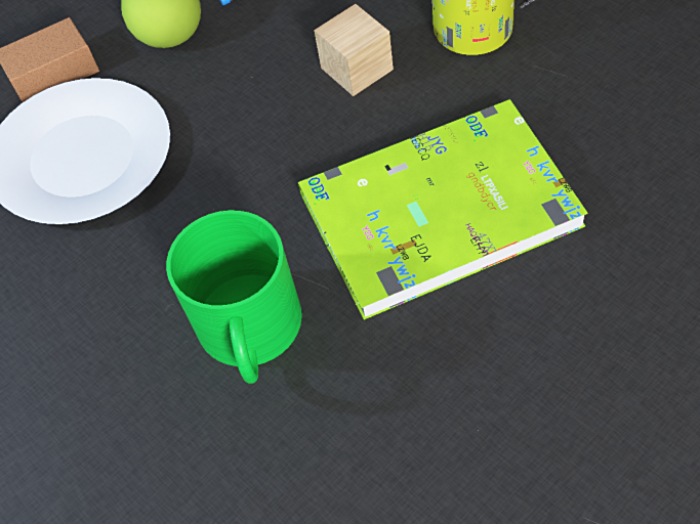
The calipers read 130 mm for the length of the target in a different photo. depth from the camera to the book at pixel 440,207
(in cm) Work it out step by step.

Actual size: about 20.8 cm
Opposite edges: (329, 251), (549, 158)
Size in the image = sqrt((549 - 329)^2 + (251 - 158)^2) = 239 px
Focal length: about 990 px
Depth = focal length * actual size / size in the image = 990 * 20.8 / 239 = 86.2 cm
